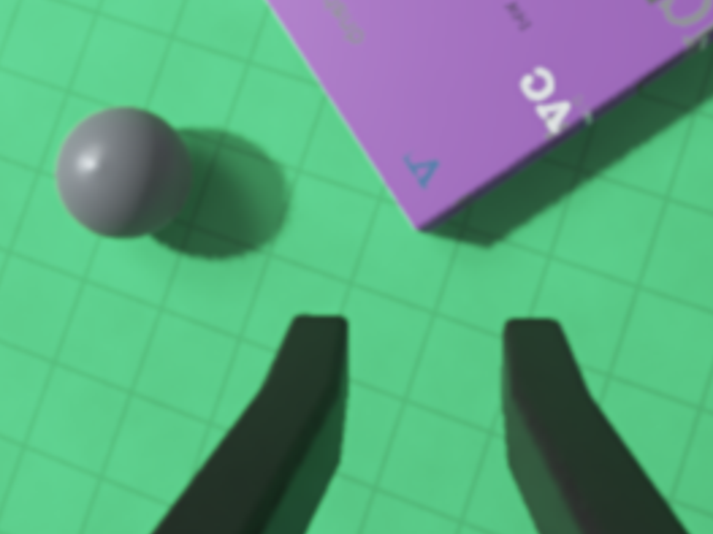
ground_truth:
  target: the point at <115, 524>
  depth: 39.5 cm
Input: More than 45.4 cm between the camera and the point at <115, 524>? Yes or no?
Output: no
